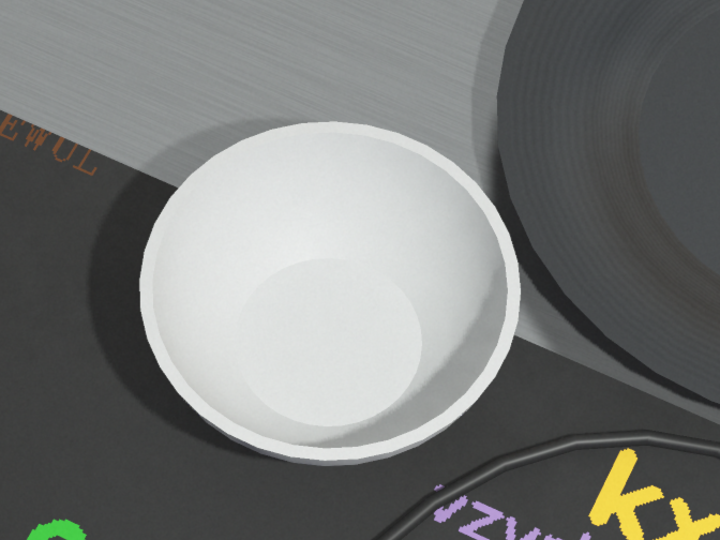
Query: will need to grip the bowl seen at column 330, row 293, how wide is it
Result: Close to 88 mm.
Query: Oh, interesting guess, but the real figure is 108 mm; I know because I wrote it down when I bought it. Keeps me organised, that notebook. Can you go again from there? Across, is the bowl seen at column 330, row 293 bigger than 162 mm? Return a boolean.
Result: False
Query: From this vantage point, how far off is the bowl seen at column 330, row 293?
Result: The depth is 775 mm.
